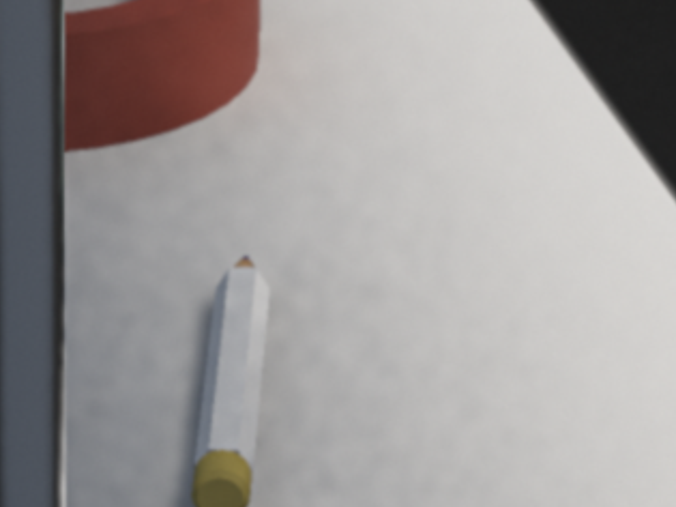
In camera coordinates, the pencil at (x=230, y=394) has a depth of 65.7 cm.
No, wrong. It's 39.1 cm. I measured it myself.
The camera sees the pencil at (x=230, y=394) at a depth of 39.1 cm.
